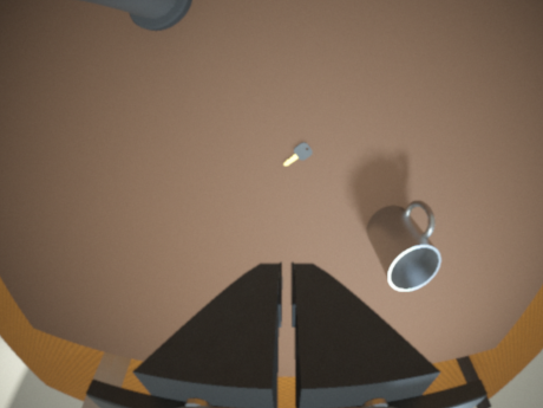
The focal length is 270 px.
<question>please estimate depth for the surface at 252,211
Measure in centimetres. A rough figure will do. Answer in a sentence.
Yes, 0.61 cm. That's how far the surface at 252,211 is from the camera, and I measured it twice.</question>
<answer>I think there's been a mix-up: it looks like 42 cm, not 0.61 cm.</answer>
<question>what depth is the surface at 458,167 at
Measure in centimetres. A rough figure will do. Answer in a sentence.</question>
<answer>I'd say 37 cm.</answer>
